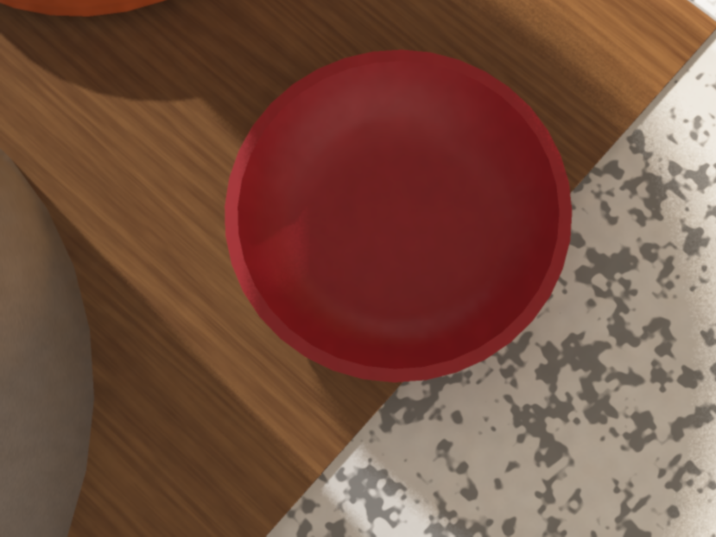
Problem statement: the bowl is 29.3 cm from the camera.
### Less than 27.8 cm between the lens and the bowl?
no

